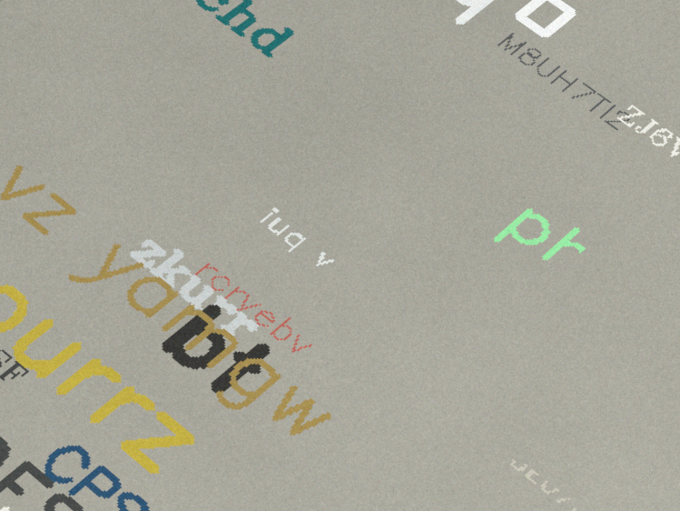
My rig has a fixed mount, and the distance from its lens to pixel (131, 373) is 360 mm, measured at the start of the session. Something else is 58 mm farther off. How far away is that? Going by the figure you gave, it's 418 mm.
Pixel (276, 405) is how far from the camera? It's 359 mm away.
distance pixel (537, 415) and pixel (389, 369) Straight line: 23 mm.
